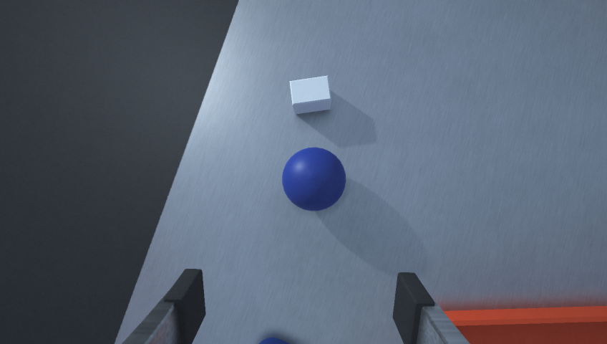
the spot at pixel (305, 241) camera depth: 30.1 cm
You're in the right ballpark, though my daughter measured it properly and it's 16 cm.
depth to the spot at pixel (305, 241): 16 cm
